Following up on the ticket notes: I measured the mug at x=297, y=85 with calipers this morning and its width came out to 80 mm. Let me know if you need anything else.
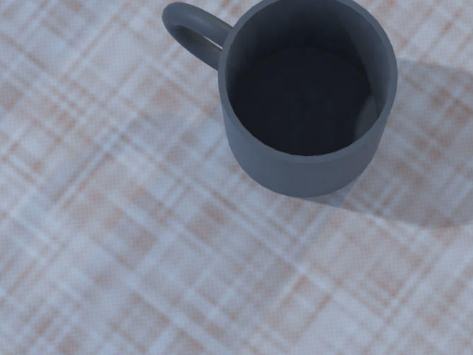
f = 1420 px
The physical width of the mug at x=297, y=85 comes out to 80 mm.
